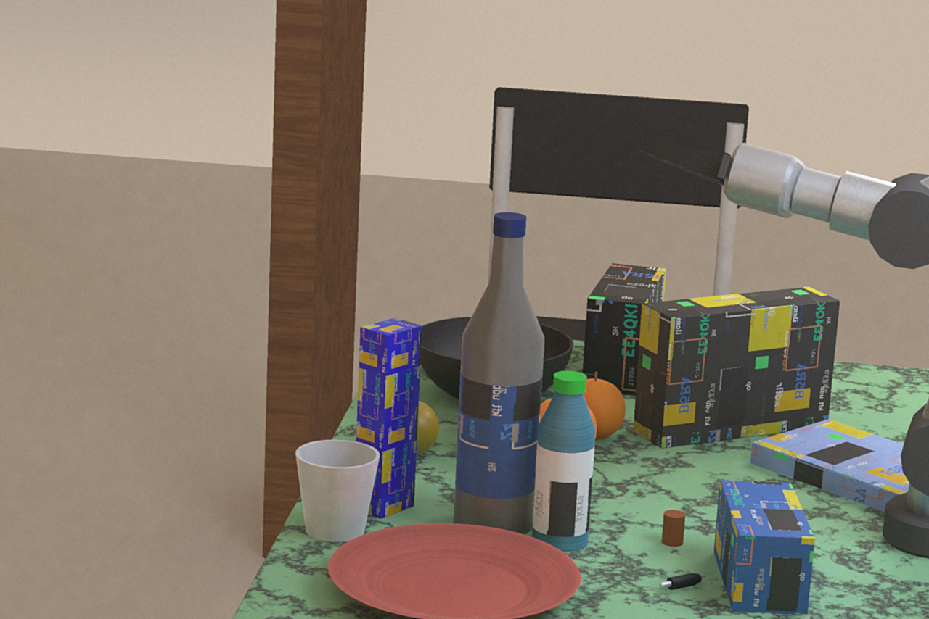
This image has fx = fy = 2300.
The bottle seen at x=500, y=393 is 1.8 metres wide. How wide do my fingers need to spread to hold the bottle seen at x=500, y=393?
It looks closer to 0.07 metres, so I'd double-check that 1.8 metres.
